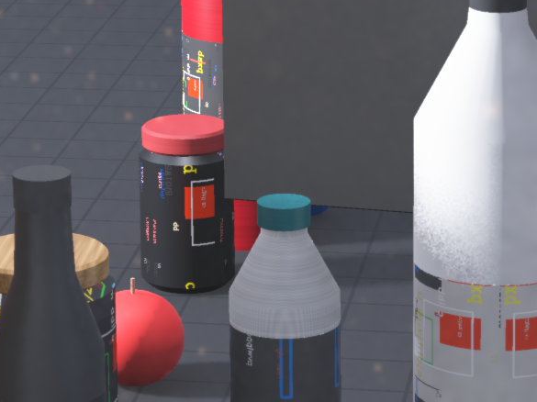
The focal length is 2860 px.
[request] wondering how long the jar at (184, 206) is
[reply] about 0.4 feet
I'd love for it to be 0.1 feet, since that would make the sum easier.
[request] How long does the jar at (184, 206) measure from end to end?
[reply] about 0.4 feet
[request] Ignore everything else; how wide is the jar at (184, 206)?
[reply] about 0.2 feet
